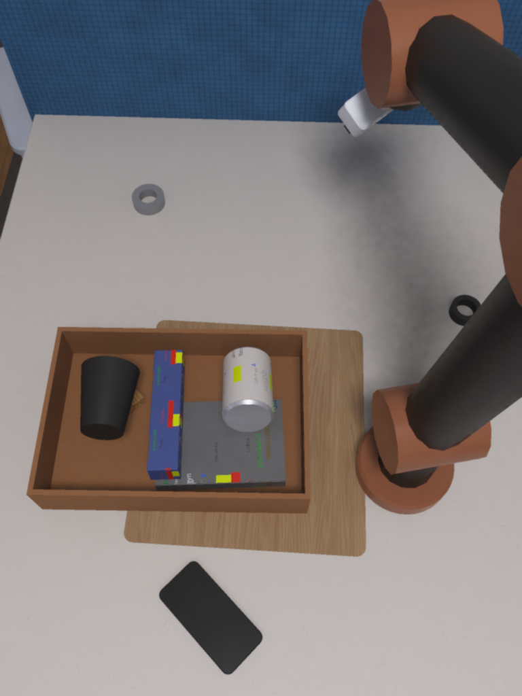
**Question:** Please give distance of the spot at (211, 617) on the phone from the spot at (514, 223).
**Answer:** 66.8 centimetres

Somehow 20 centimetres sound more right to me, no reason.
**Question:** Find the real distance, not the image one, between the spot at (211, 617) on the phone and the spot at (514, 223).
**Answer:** 66.8 centimetres

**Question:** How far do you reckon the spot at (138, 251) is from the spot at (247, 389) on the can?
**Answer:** 38.4 centimetres

